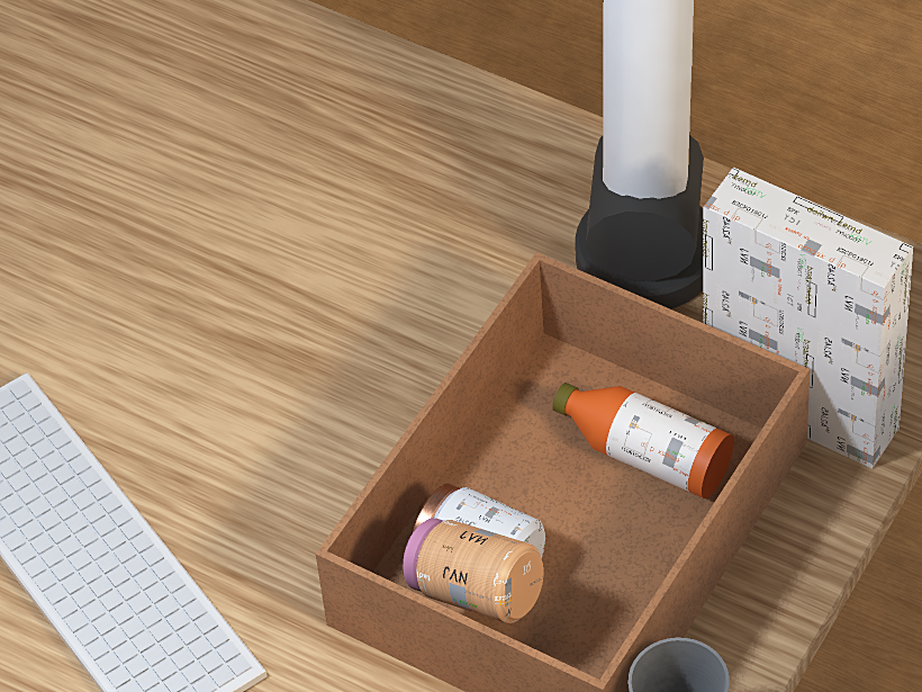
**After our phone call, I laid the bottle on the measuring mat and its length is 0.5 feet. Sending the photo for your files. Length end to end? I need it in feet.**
0.5 feet

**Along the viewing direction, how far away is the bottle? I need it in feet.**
8.7 feet

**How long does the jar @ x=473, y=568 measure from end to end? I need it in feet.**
0.3 feet

